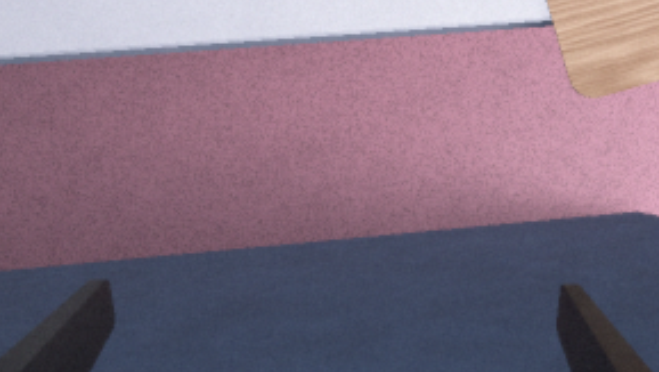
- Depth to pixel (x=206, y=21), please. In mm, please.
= 412
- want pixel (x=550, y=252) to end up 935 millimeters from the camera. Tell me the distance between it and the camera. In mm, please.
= 866
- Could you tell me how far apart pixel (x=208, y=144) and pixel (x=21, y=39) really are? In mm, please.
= 738
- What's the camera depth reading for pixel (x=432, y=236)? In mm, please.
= 1101
